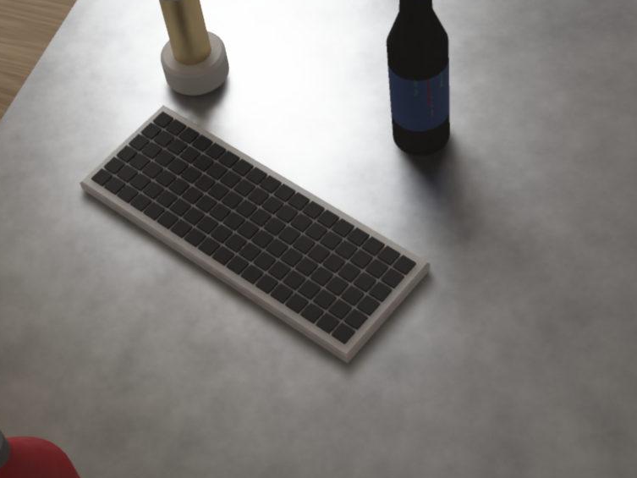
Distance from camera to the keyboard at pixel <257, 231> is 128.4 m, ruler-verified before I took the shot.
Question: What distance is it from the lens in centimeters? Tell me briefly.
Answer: It looks closer to 128.4 centimetres, so I'd double-check that 128.4 m.

